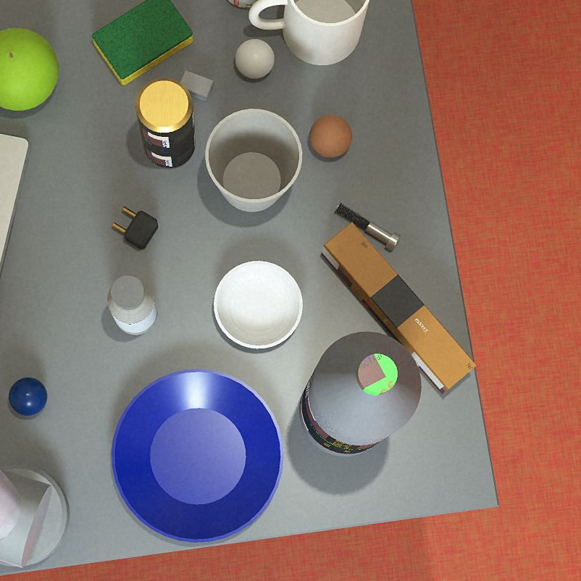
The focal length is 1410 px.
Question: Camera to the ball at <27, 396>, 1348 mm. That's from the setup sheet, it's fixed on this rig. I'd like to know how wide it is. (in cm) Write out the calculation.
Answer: Depth = 134.8 cm (given)
Endpoints: (9, 396), (46, 396)
Size in pixels = 46 - 9 = 37 px
Actual size = depth × size in pixels / focal length = 134.8 × 37 / 1410 = 3.5 cm
